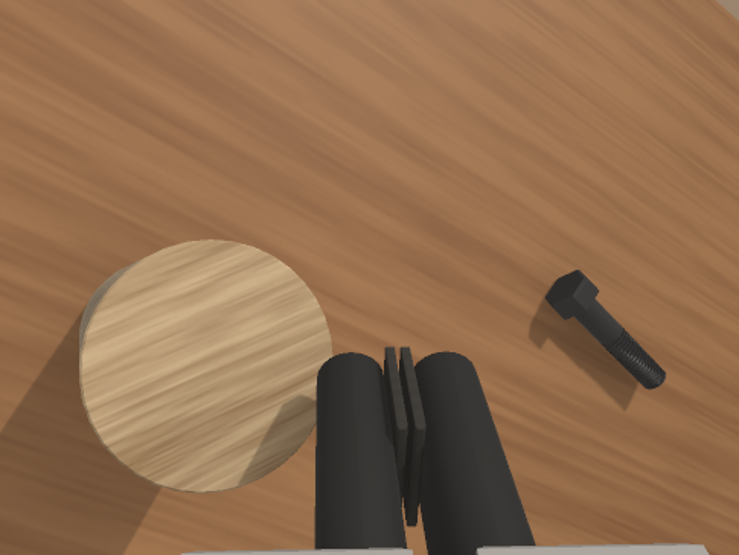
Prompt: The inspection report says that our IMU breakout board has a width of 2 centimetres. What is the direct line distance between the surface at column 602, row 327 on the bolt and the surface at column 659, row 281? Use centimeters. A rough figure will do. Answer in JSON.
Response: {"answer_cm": 4}

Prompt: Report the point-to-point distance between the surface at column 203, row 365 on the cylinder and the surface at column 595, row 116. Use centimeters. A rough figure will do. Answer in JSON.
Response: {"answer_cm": 16}

